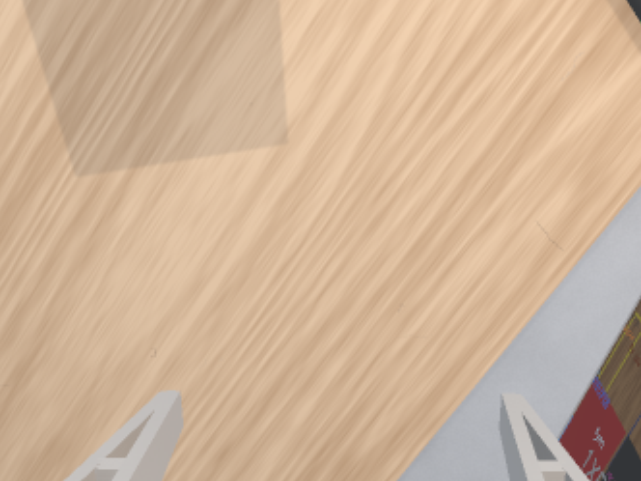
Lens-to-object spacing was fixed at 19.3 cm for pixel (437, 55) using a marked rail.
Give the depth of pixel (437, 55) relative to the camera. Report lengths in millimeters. 193 mm from the camera.
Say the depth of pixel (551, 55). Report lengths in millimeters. 190 mm from the camera.
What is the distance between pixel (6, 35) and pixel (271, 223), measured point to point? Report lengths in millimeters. It comes to 88 mm.
